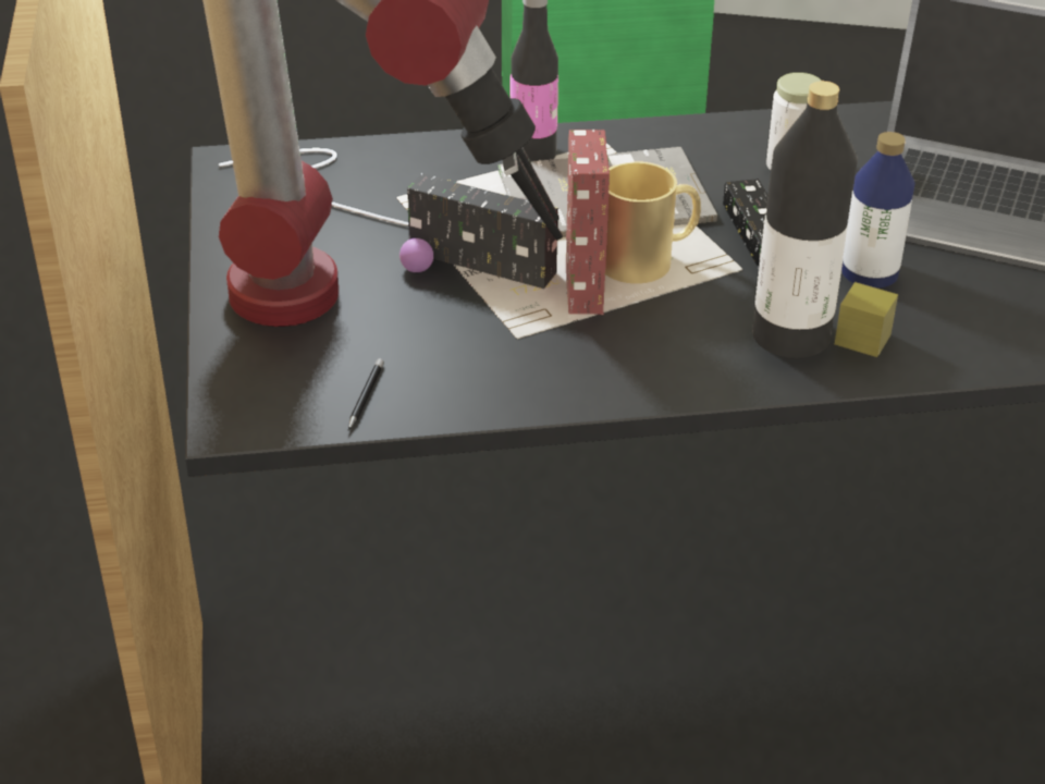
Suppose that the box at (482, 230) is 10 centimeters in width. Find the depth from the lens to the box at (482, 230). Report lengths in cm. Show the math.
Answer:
True size = 10.0 cm (from the question)
Opposite edges: (471, 269), (492, 191)
Size in pixels = √((492 − 471)² + (269 − 191)²) = 81 px
Focal length ≈ 1680 px
Distance from the camera = focal length × true size / size in pixels = 1680 × 10.0 / 81 = 207.4 cm
